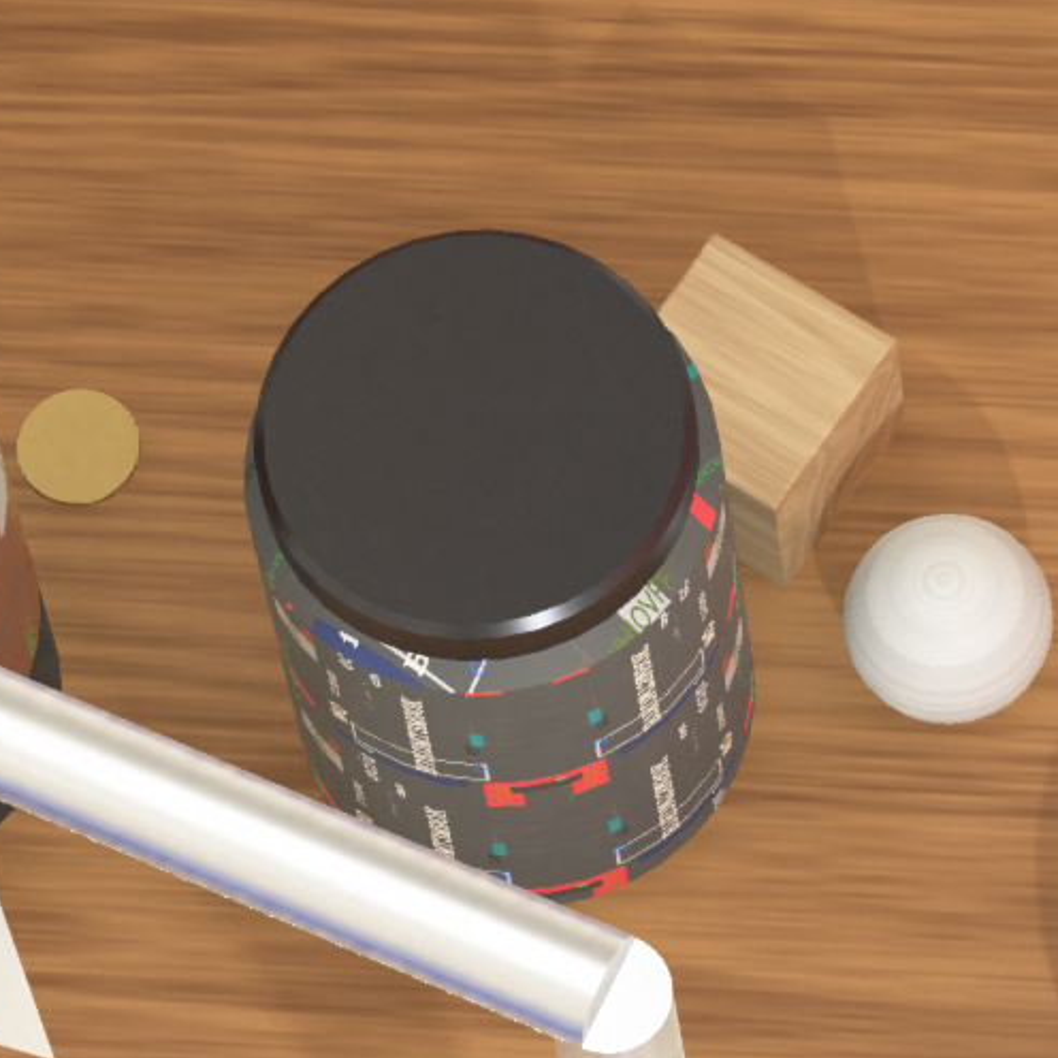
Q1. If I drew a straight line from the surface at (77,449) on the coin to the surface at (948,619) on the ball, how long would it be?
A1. Roughly 0.18m.

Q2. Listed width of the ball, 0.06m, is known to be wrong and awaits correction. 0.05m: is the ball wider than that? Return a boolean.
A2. False

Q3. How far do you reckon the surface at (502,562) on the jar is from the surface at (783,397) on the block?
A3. Roughly 0.13m.

